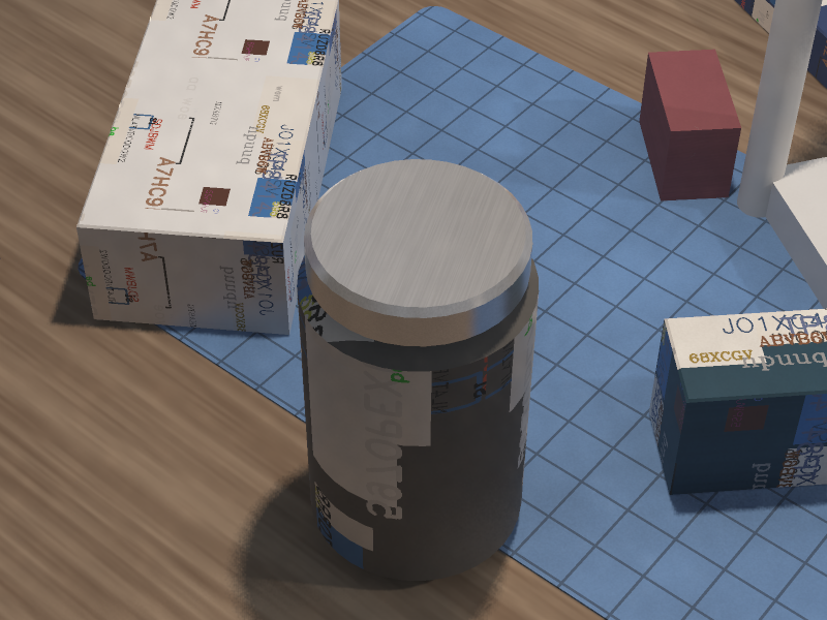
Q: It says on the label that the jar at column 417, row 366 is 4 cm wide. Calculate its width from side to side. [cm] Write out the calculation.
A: True size = 4.0 cm (given)
There's nothing to calculate: the width is 4.0 cm.
